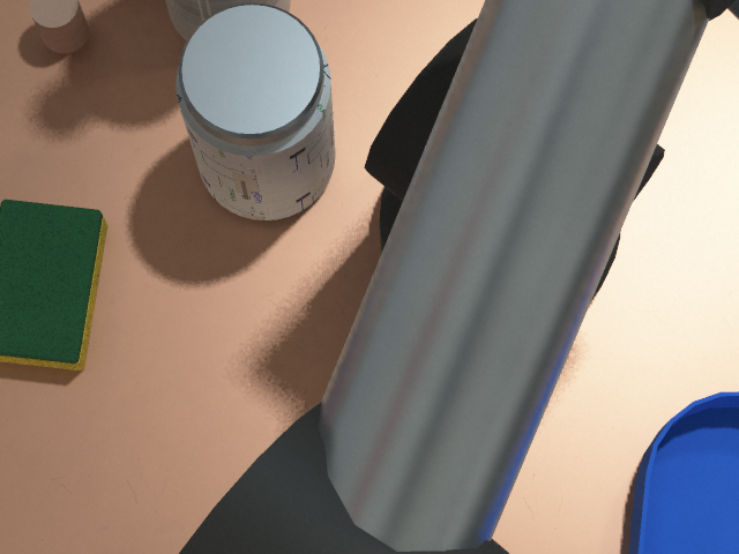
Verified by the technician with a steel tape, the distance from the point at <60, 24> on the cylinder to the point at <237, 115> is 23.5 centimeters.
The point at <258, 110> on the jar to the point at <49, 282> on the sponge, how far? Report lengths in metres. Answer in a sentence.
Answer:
The 3D distance between the point at <258, 110> on the jar and the point at <49, 282> on the sponge comes to 0.237m.
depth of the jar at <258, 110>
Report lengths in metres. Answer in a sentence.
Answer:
Measured from the camera, the jar at <258, 110> is 1.16m away.
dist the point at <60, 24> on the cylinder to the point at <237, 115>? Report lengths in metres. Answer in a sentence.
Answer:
The vector from the point at <60, 24> on the cylinder to the point at <237, 115> has a length of 0.235m.
